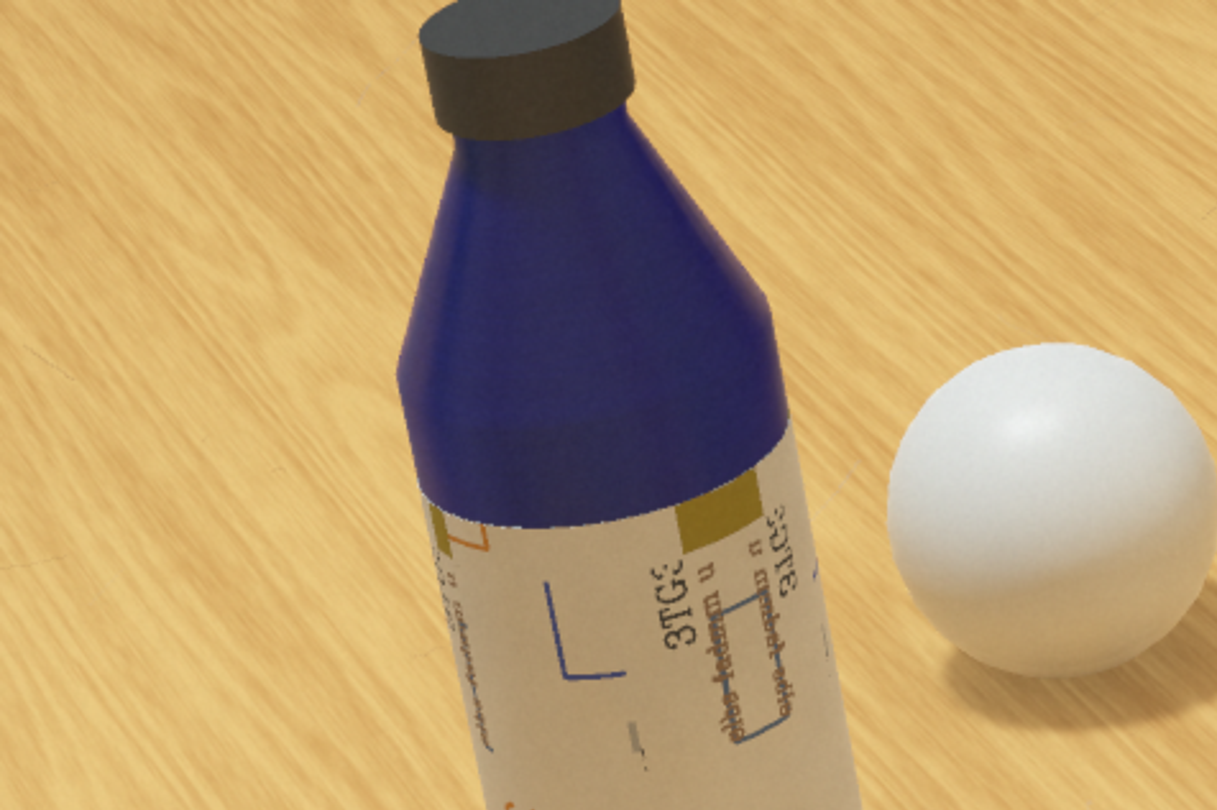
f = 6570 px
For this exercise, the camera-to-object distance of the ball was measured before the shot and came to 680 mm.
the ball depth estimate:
680 mm.
